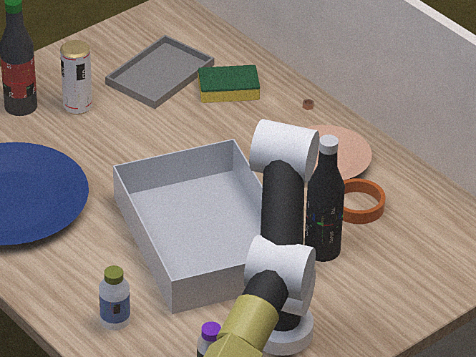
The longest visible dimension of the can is 0.14 m.
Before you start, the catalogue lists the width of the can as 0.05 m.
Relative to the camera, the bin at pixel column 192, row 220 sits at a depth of 2.92 m.
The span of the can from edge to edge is 0.05 m.
